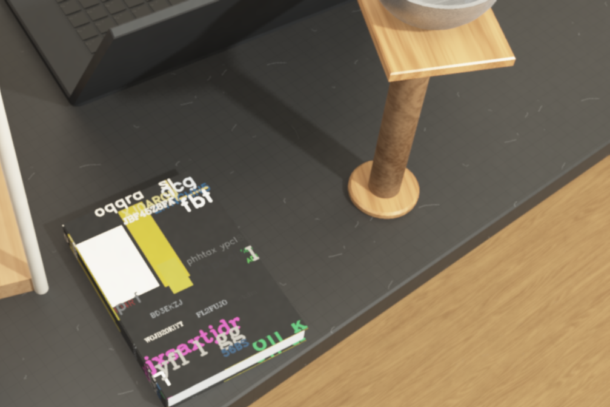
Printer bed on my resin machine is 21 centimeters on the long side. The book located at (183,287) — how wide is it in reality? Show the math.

Depth: about 77.9 cm
Endpoints: (115, 323), (248, 244)
Size in pixels = sqrt((248 - 115)^2 + (323 - 244)^2) = 155 px
Focal length: about 1000 px
Real size = depth * size in pixels / focal length = 77.9 * 155 / 1000 = 12.1 cm
